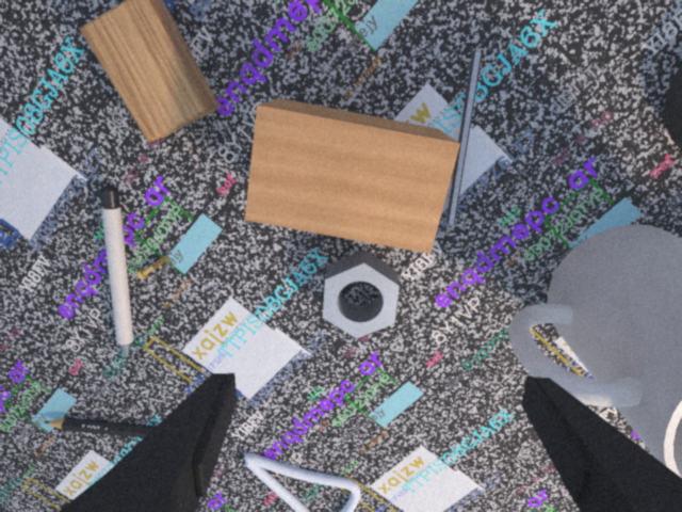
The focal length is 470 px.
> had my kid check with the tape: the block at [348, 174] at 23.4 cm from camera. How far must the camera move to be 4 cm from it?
That would be 19.4 cm.
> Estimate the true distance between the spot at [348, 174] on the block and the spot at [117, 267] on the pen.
I get 18.5 cm.
